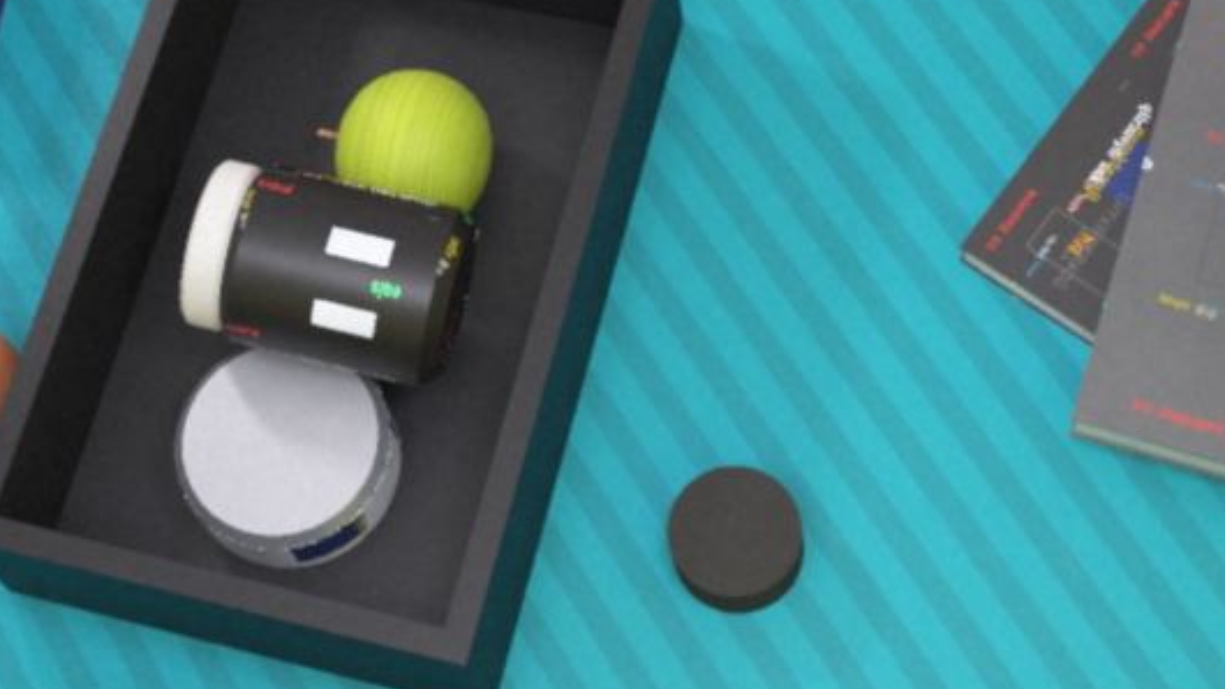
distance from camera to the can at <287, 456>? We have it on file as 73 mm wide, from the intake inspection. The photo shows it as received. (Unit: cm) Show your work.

Real size: about 7.3 cm, as given
Opposite edges: (175, 435), (393, 489)
Size in pixels = sqrt((393 - 175)^2 + (489 - 435)^2) = 225 px
Focal length: about 2930 px
Distance from the camera = focal length * real size / size in pixels = 2930 * 7.3 / 225 = 95.1 cm
